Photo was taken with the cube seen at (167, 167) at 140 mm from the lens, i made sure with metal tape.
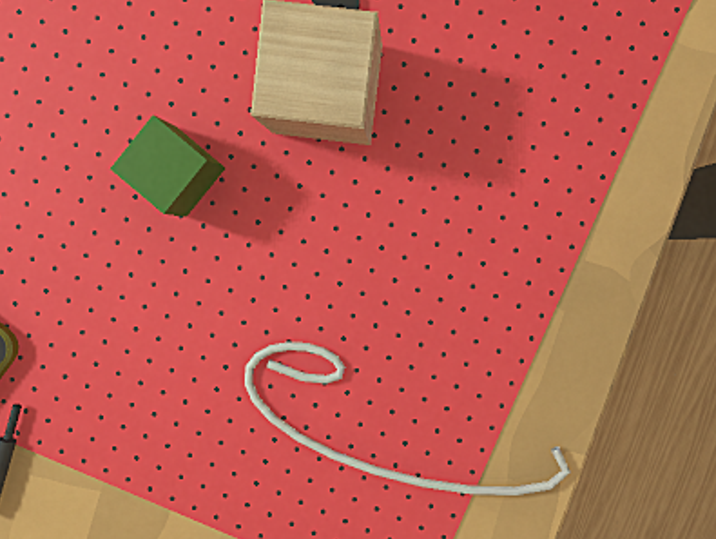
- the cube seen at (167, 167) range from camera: 140 mm
